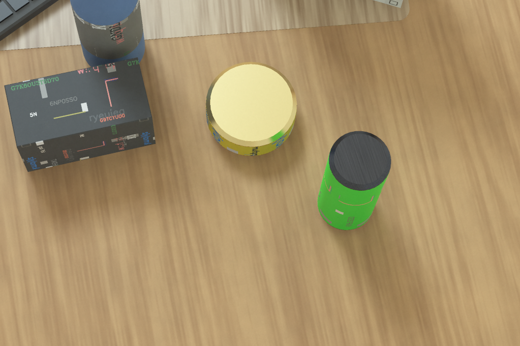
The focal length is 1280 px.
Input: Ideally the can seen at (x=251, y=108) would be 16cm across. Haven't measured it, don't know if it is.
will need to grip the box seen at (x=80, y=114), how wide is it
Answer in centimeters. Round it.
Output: 12
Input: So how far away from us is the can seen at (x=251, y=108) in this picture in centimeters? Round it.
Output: 119
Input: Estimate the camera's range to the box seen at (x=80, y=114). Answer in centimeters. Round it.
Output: 113
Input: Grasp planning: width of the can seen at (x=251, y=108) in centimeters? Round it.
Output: 8
